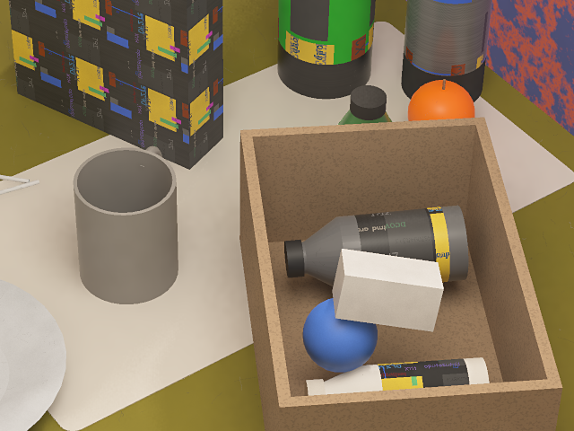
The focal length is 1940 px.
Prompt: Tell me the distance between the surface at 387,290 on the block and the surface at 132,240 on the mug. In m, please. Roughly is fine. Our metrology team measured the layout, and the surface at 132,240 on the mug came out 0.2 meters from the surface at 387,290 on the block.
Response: 0.2 meters

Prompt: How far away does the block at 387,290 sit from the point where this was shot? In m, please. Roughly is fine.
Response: 1.3 meters

